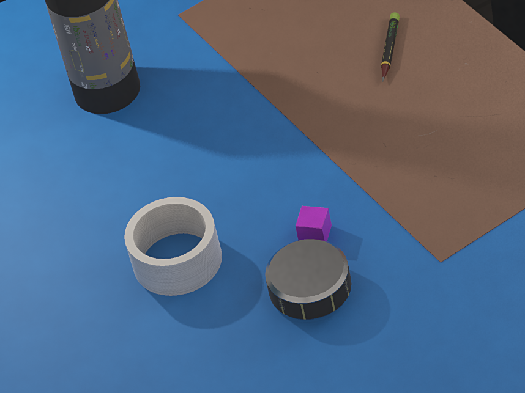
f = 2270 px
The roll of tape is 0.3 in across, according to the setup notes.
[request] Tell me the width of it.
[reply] It looks closer to 0.3 feet, so I'd double-check that 0.3 in.
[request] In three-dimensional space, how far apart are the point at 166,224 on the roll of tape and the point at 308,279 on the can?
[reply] About 0.6 feet.
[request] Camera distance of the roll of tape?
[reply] About 7.8 feet.
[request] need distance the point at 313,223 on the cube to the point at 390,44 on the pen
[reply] About 0.9 feet.
